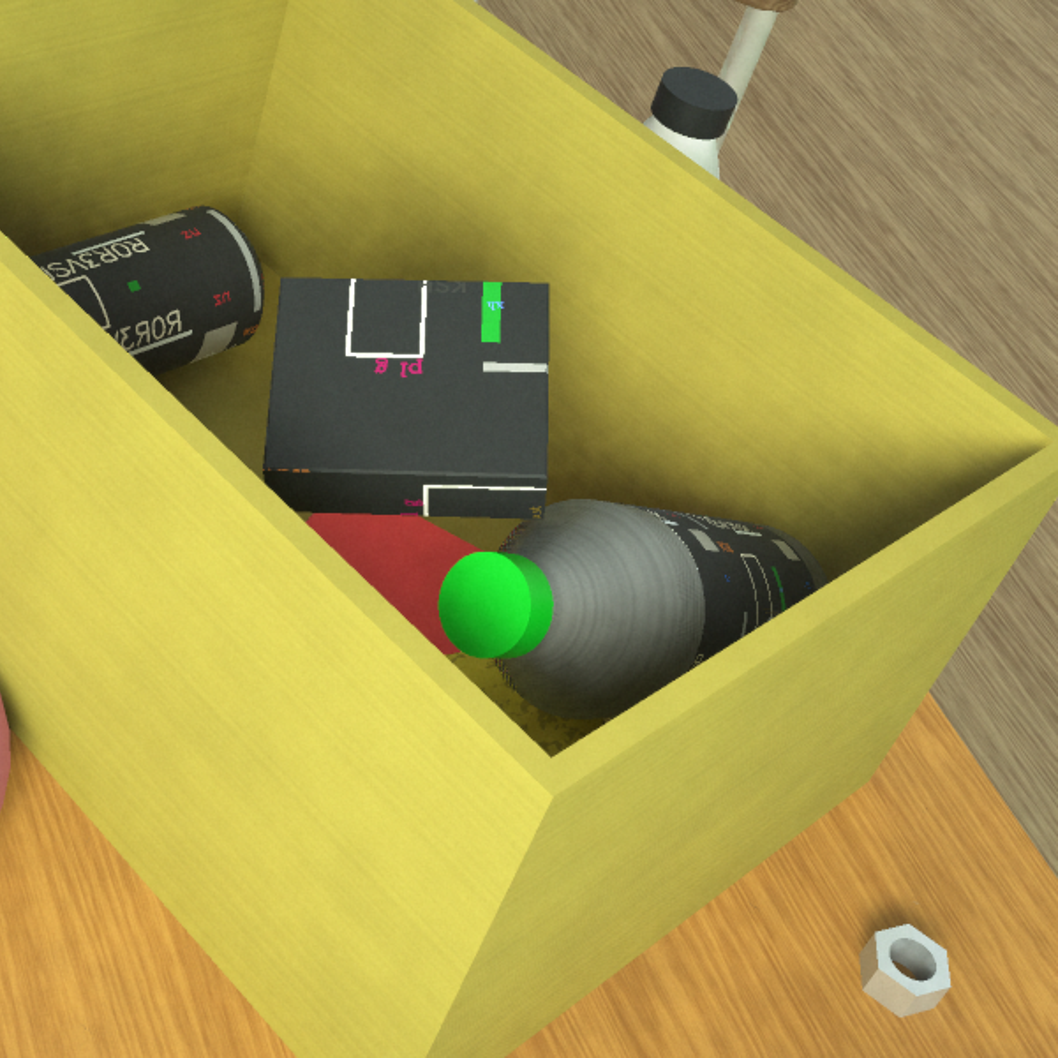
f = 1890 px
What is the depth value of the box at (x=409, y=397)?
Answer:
Approx. 56.6 cm.
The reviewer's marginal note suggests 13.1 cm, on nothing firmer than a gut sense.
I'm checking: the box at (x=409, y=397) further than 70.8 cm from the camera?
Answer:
No.
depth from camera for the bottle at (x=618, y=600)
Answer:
Approx. 54.9 cm.
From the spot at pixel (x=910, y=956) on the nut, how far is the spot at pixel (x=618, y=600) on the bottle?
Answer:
Approx. 19.9 cm.
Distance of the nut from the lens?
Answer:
Approx. 65 cm.
